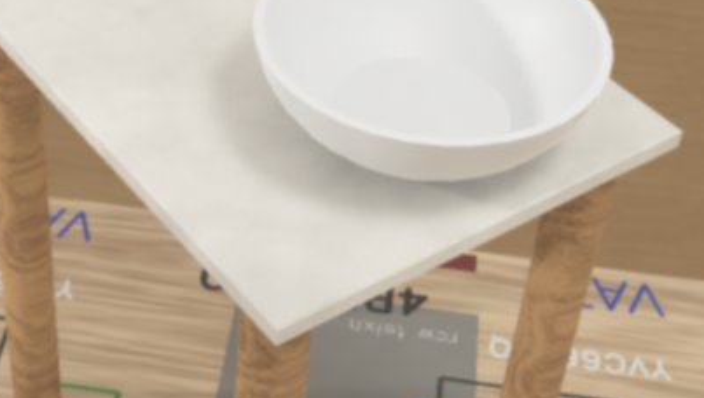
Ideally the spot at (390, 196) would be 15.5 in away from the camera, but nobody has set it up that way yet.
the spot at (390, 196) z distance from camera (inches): 18
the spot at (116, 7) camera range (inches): 20.4
